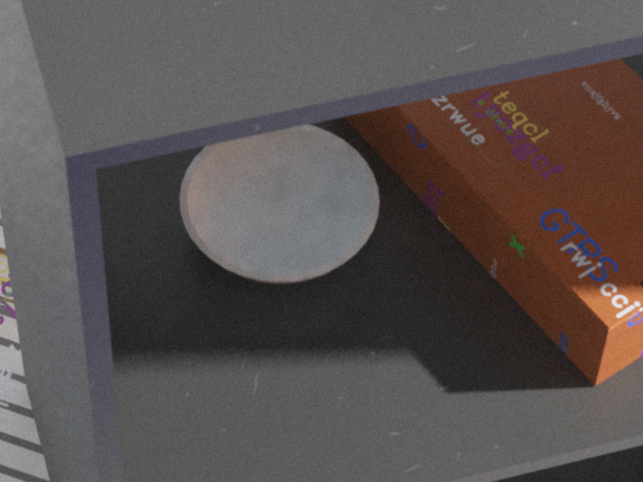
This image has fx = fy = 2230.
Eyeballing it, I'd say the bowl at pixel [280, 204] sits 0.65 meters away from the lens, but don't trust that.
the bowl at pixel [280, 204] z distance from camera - 0.877 meters
